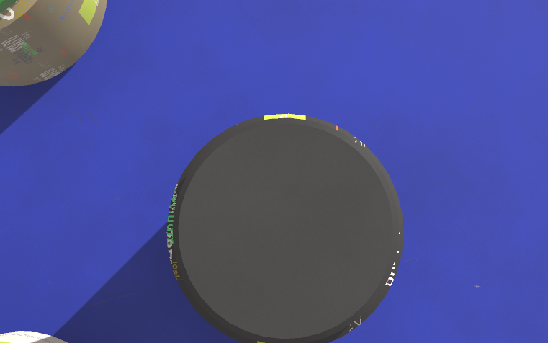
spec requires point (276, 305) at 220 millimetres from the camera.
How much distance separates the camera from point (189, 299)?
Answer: 484 millimetres
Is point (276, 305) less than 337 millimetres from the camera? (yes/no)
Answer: No
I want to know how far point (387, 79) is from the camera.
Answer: 620 millimetres
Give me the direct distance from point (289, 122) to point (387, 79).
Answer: 160 millimetres
